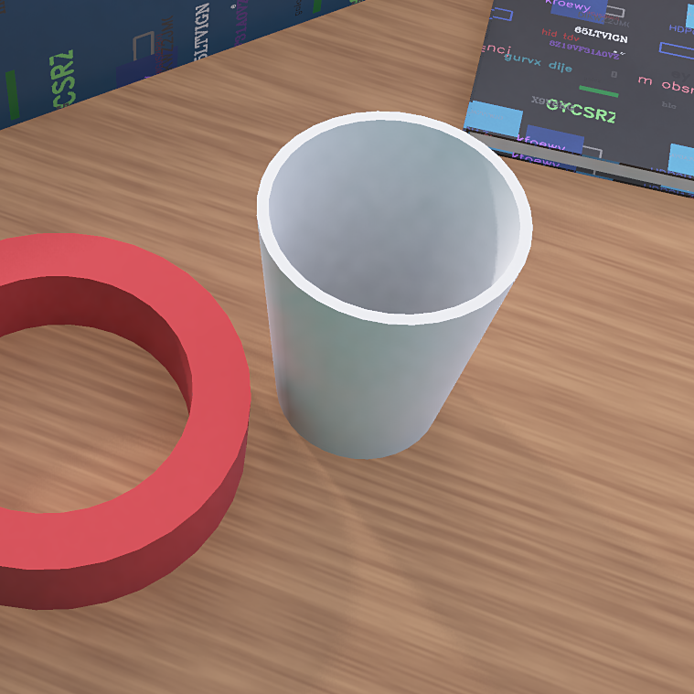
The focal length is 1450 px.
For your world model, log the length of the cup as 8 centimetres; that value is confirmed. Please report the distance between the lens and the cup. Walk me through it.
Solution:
Real size = 8.0 cm (given)
Edge pixels: (282, 411), (448, 124)
Size in pixels = sqrt((448 - 282)^2 + (411 - 124)^2) = 332 px
Distance from the camera = focal length * real size / size in pixels = 1450 * 8.0 / 332 = 34.9 cm
